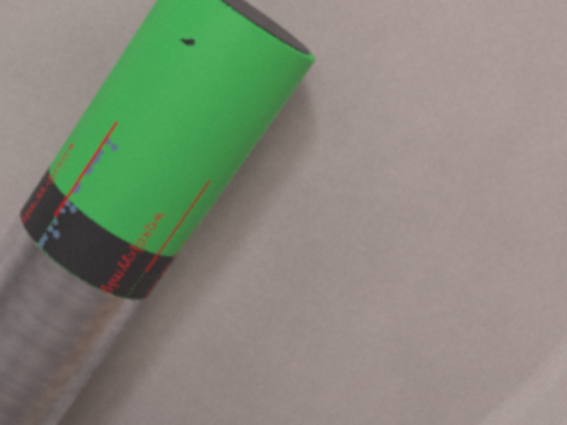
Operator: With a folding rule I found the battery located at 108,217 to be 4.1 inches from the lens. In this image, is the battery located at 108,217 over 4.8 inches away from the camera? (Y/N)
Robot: N
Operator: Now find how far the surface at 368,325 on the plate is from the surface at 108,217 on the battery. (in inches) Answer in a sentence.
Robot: The surface at 108,217 on the battery and the surface at 368,325 on the plate are 1.4 inches apart.
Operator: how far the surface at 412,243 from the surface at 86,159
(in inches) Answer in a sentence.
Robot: The straight-line distance between the surface at 412,243 and the surface at 86,159 is 1.5 inches.
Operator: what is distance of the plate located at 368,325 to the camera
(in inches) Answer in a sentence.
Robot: Measured from the camera, the plate located at 368,325 is 5 inches away.
